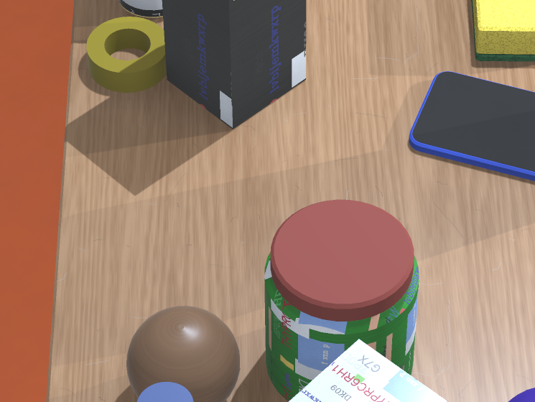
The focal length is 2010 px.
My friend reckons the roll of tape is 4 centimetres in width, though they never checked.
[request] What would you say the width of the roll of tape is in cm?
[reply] 5 centimetres.
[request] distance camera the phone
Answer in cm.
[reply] 136 centimetres.
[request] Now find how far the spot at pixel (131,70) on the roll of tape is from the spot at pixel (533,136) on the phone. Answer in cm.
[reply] 28 centimetres.
